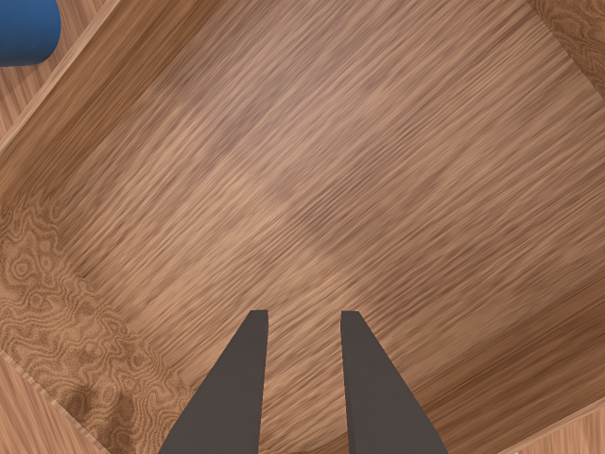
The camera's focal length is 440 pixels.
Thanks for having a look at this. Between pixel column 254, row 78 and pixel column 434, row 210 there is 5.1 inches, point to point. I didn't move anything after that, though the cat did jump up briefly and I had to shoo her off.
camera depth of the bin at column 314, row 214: 10.6 inches
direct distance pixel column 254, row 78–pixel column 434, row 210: 5.1 inches
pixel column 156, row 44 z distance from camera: 8.9 inches
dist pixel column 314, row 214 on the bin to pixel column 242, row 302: 3.1 inches
